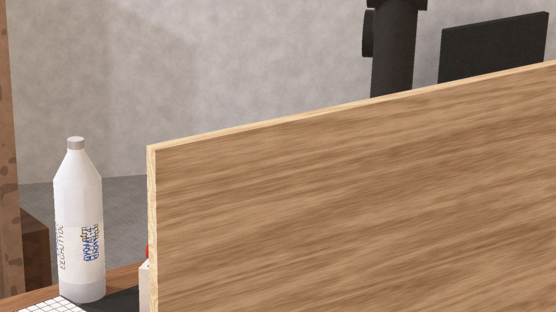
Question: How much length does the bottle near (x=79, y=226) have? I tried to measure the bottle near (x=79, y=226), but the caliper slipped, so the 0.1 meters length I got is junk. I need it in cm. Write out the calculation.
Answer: Distance from the camera ~ 216.1 cm
Endpoints: (75, 136), (82, 302)
Size in the image = sqrt((82 - 75)**2 + (302 - 136)**2) = 166 px
Focal length ~ 1170 px
Physical size = distance from the camera * size in the image / focal length = 216.1 * 166 / 1170 = 30.7 cm
